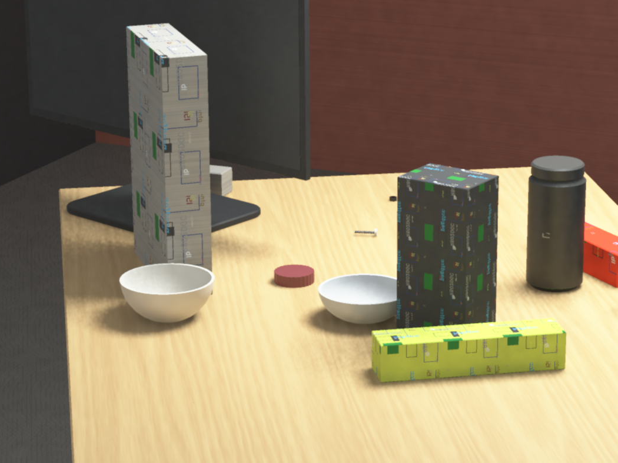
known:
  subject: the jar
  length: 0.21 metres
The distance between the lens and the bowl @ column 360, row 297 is 3.04 metres.
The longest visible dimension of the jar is 0.21 metres.
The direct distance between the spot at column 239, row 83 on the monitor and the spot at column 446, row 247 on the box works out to 0.62 metres.
